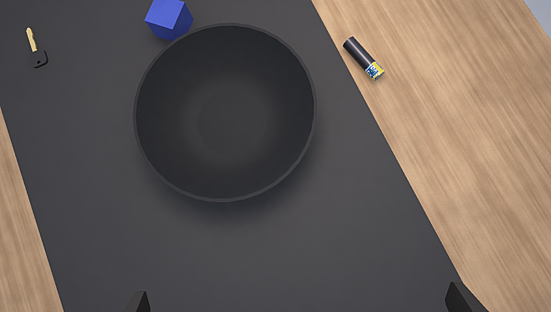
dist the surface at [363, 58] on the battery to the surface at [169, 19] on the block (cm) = 20.1
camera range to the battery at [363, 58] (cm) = 37
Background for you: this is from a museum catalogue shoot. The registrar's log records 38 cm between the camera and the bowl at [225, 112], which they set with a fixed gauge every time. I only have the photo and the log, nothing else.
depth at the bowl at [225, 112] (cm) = 38
